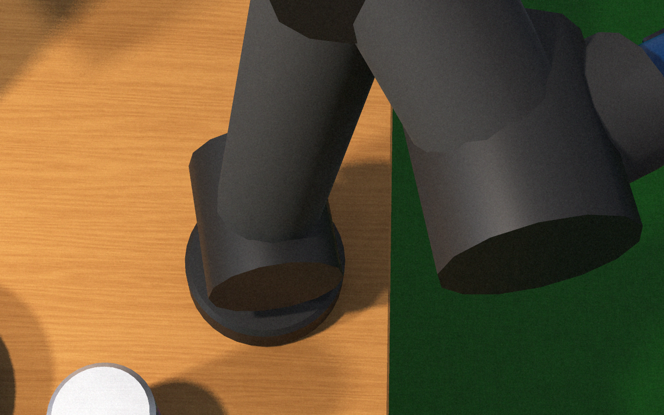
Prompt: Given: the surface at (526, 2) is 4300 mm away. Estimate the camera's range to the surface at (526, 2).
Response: 4300 mm

